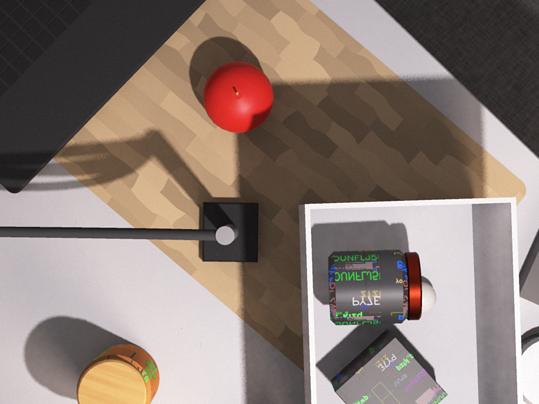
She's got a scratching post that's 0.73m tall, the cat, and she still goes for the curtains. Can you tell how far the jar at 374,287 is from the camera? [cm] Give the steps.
Actual size ≈ 9.6 cm
Opposite edges: (328, 288), (421, 285)
Apparent size = √((421 - 328)² + (288 - 285)²) = 93 px
Focal length ≈ 1200 px
Distance = focal length · actual size / apparent size = 1200 · 9.6 / 93 = 123.9 cm
